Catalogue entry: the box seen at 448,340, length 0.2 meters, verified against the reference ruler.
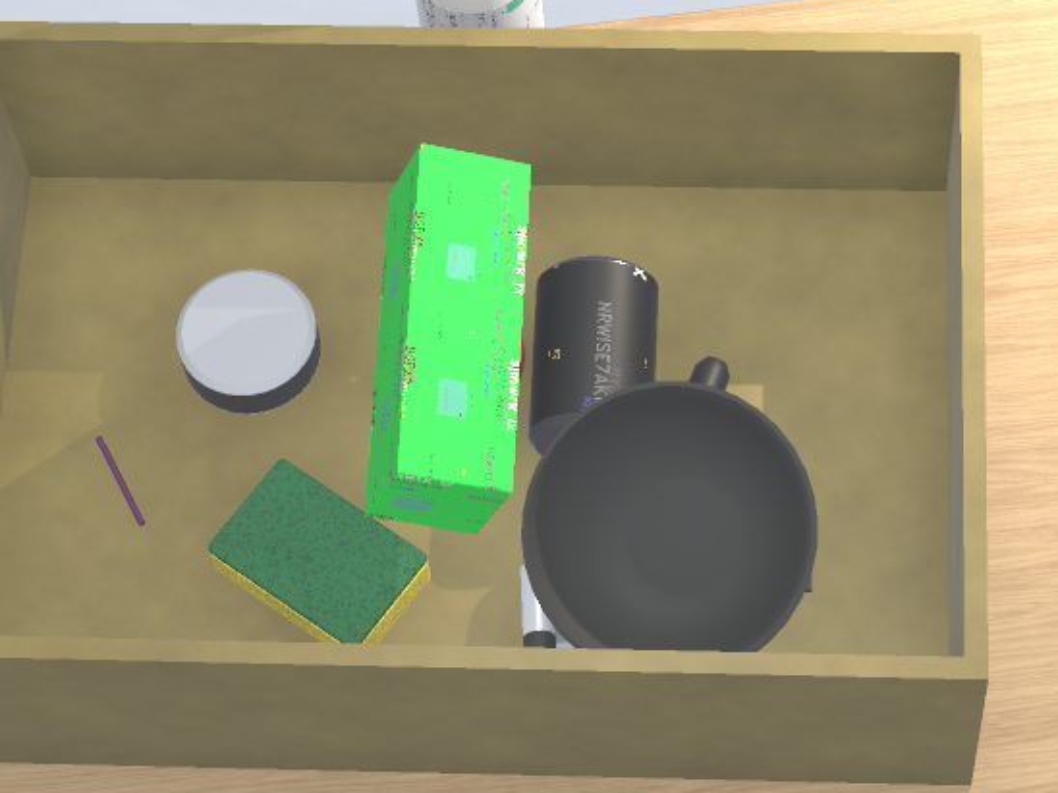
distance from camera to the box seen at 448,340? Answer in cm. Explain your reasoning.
Real size ~ 20.0 cm (given)
Edge pixels: (436, 527), (464, 153)
Apparent size = sqrt((464 - 436)**2 + (527 - 153)**2) = 375 px
Focal length ~ 3540 px
Depth = focal length * real size / apparent size = 3540 * 20.0 / 375 = 188.8 cm
